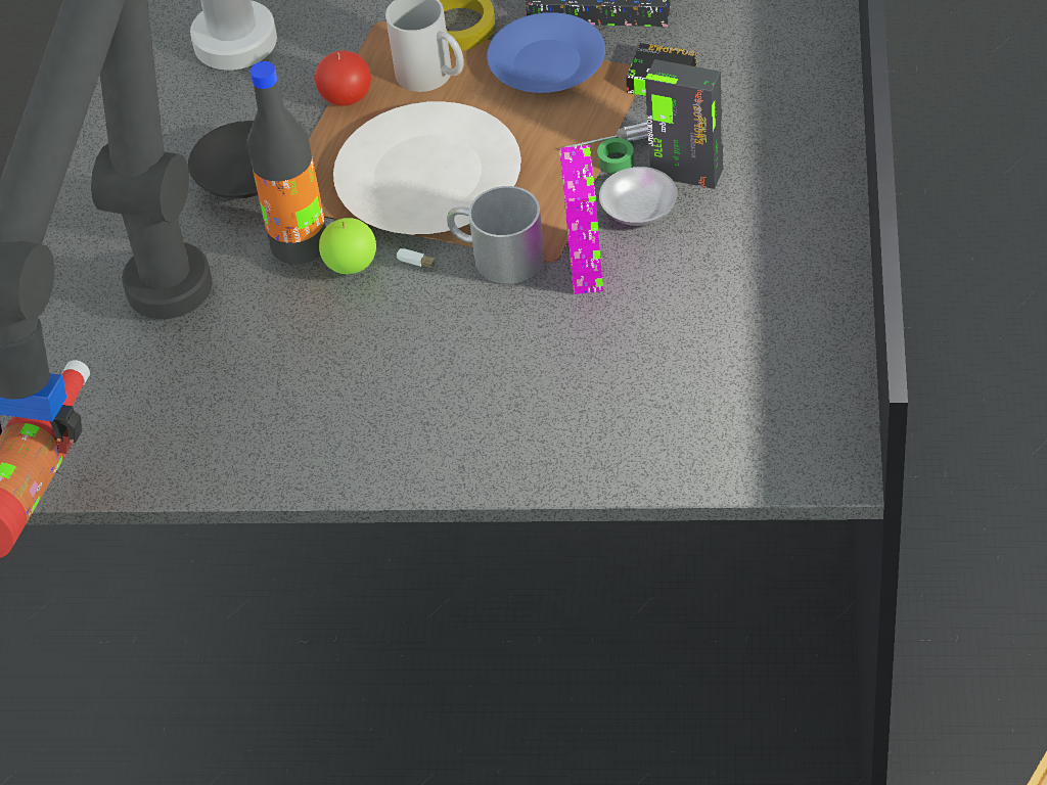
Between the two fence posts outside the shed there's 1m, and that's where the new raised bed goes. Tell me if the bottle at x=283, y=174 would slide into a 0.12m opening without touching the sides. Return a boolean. True
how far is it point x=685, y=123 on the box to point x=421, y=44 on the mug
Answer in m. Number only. 0.4
